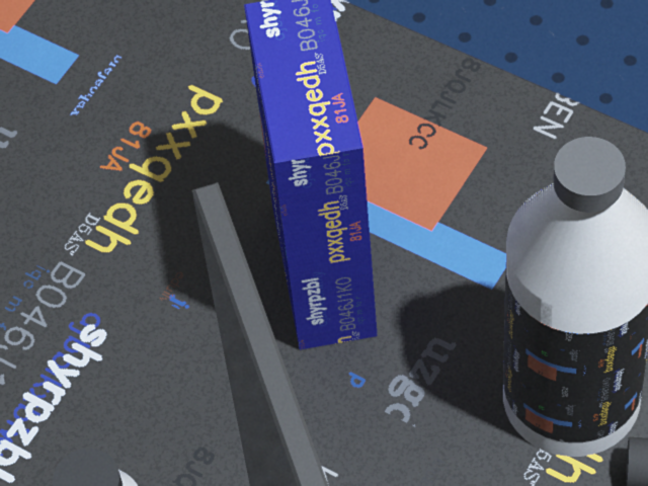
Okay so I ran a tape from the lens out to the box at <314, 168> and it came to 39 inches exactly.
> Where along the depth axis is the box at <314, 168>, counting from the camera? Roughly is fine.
39 inches
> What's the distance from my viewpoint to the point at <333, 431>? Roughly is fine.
43 inches
